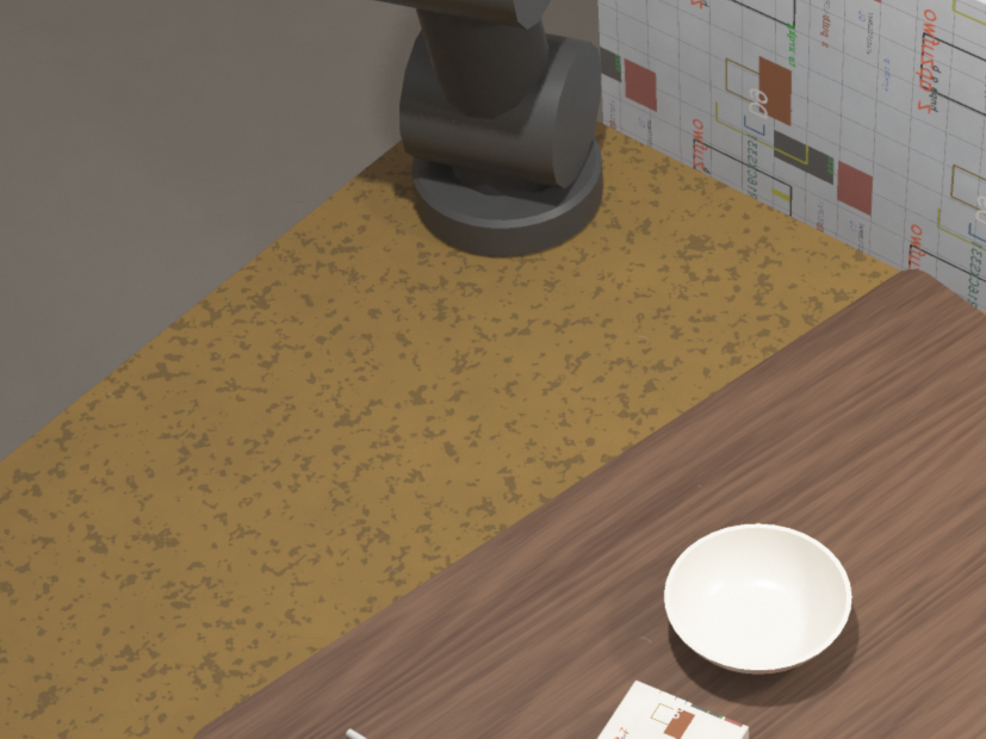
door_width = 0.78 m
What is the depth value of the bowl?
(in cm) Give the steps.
True size ~ 11.5 cm
Edge pixels: (665, 599), (850, 599)
Apparent size = 850 - 665 = 185 px
Focal length ~ 2710 px
Distance from the camera = focal length * true size / apparent size = 2710 * 11.5 / 185 = 168.5 cm
